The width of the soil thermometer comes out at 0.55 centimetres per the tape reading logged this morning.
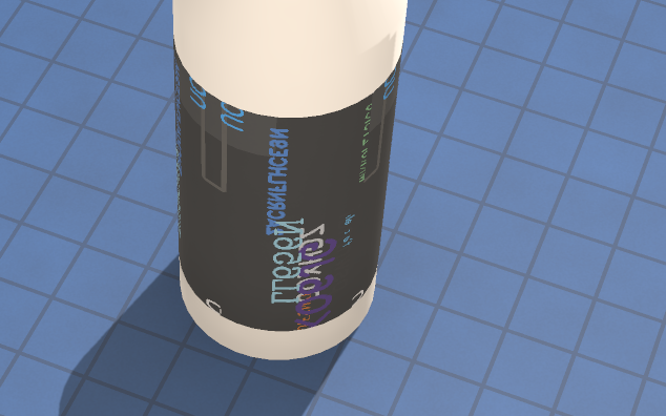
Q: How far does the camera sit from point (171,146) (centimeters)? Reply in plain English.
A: Depth: 59.7 centimetres.
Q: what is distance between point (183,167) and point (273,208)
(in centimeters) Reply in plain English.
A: Around 3.1 centimetres.
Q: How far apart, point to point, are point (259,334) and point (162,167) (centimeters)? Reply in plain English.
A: About 7.9 centimetres.
